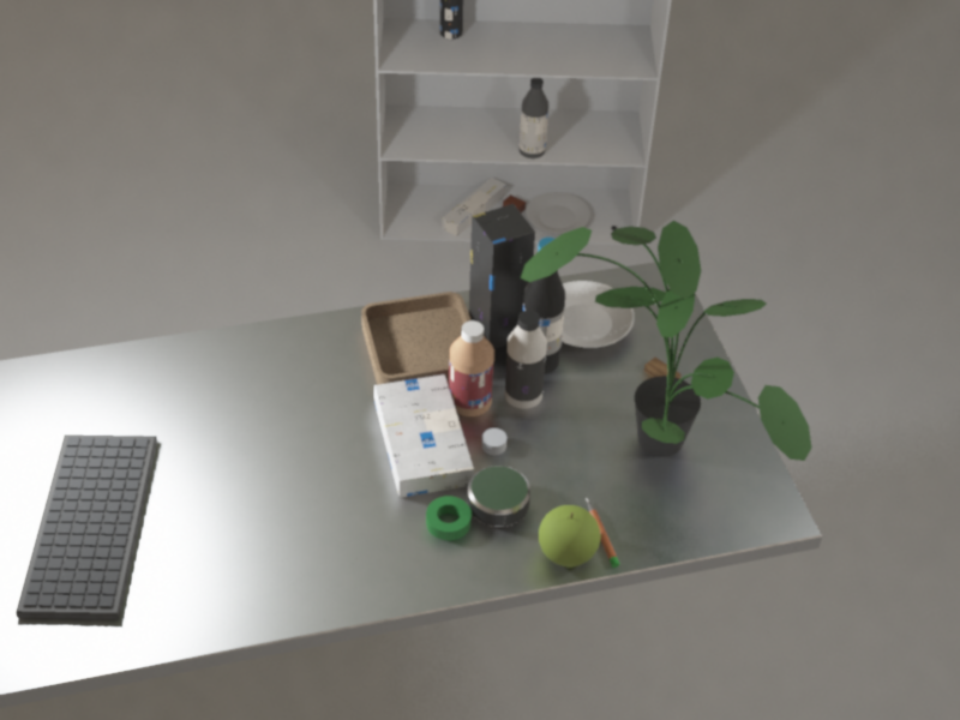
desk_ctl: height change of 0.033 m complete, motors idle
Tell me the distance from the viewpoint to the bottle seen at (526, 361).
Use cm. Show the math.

Actual span ≈ 5.4 cm
Endpoints: (506, 357), (545, 360)
Apparent span = √((545 − 506)² + (360 − 357)²) = 39 px
Focal length ≈ 1430 px
Depth = focal length × actual span / apparent span = 1430 × 5.4 / 39 = 198.0 cm
